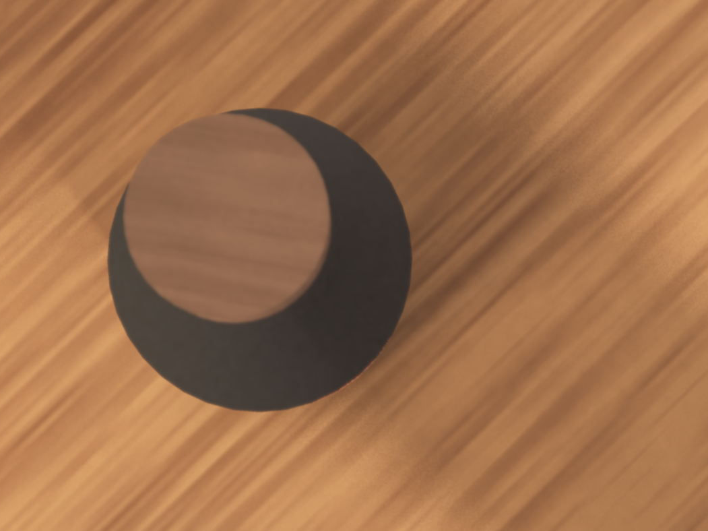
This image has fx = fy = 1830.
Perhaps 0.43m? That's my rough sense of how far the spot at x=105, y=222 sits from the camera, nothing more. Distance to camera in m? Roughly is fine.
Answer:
~0.5m
